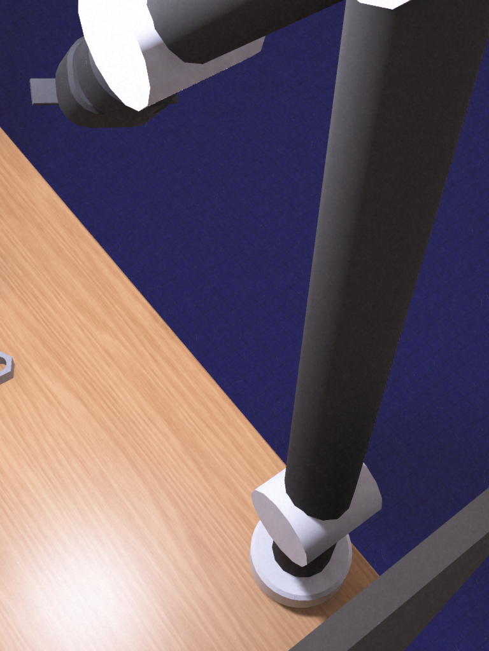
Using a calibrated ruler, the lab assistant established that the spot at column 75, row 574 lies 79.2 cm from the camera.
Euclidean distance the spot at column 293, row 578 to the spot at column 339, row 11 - 202.3 cm
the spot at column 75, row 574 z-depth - 79.2 cm
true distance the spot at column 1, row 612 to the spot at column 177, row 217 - 137.2 cm
